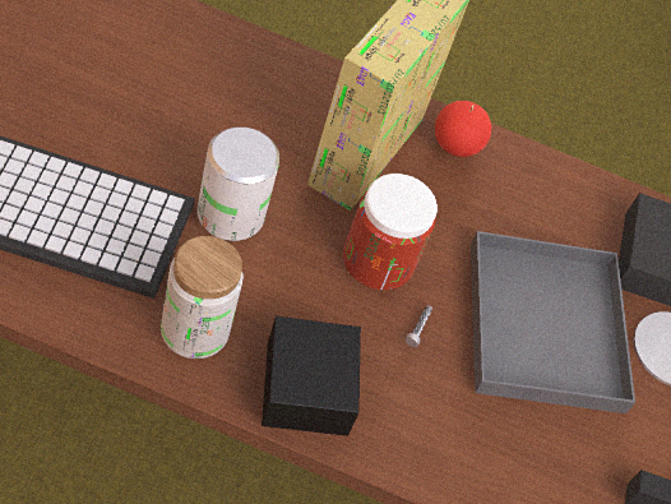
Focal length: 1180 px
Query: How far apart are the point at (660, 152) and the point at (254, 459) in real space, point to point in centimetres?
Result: 114.3
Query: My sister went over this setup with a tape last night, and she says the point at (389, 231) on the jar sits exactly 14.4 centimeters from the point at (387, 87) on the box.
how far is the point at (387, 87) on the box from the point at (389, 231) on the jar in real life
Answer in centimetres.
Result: 14.4
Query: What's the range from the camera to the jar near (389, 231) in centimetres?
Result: 118.3
